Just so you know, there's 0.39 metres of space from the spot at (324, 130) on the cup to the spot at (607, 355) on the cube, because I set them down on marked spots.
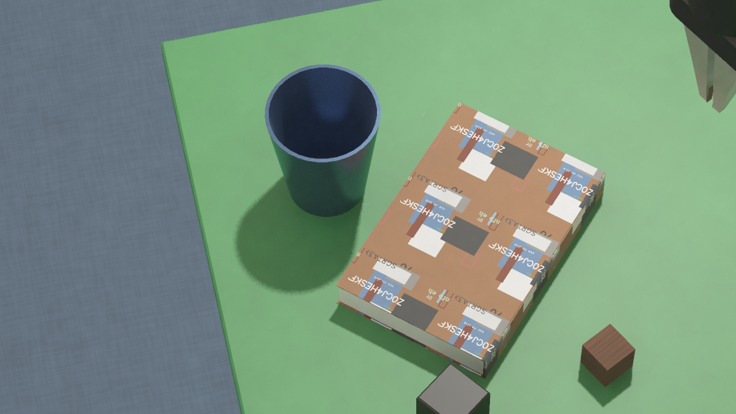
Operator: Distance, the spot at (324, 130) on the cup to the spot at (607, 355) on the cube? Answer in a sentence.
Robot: The direct distance between the spot at (324, 130) on the cup and the spot at (607, 355) on the cube works out to 0.39 metres.
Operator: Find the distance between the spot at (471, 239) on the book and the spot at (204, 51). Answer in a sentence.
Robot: As the crow flies, the spot at (471, 239) on the book to the spot at (204, 51) is 0.39 metres.
